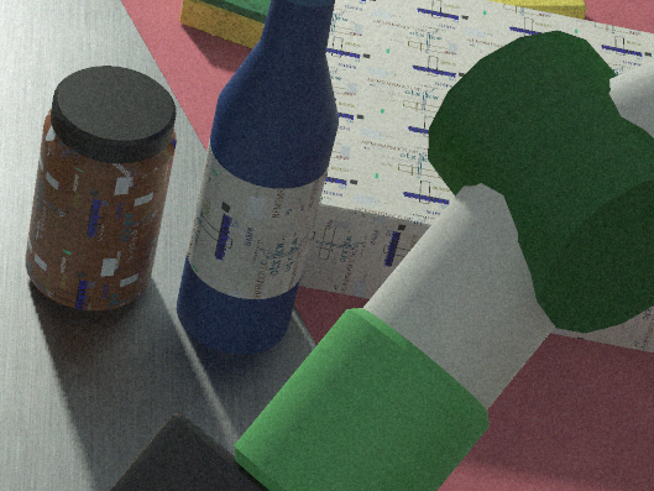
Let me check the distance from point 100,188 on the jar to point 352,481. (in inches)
19.2
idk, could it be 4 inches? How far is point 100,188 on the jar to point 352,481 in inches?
19.2
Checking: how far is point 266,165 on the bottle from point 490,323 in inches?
17.3
